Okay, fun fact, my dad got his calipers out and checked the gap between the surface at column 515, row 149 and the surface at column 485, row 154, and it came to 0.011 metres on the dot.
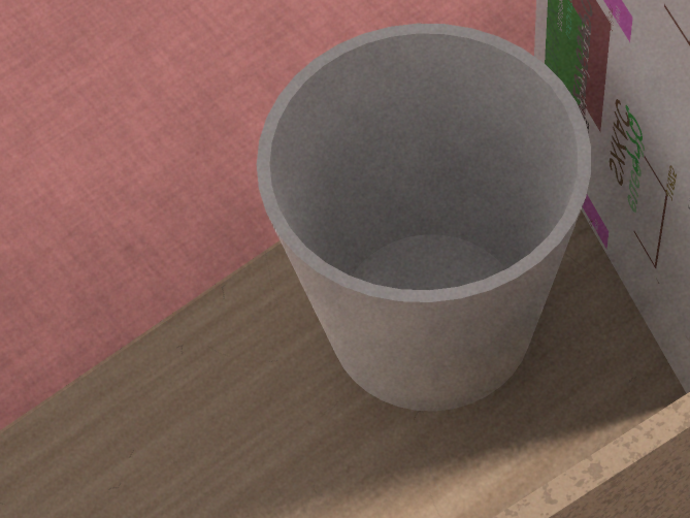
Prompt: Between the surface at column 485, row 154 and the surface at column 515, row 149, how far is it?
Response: 0.011 metres.

